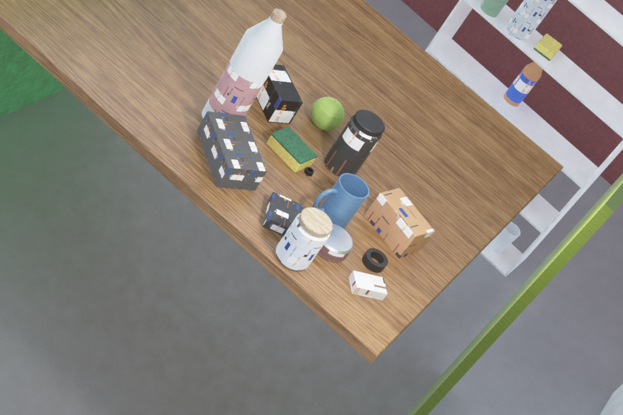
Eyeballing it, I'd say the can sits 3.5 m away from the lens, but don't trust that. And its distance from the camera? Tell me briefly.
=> About 2.41 m from the camera.
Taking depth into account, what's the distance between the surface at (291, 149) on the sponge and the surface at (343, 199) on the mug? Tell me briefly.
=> Estimated: 0.21 m.
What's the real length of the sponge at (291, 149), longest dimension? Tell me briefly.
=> Around 0.11 m long.
